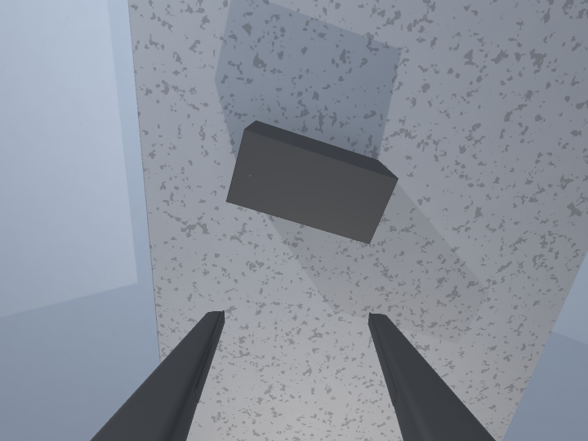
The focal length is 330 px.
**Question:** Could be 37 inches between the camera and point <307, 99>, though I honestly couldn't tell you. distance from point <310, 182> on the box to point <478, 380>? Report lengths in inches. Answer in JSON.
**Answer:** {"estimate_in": 16.5}

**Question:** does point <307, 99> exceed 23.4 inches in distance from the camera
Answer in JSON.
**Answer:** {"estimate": false}

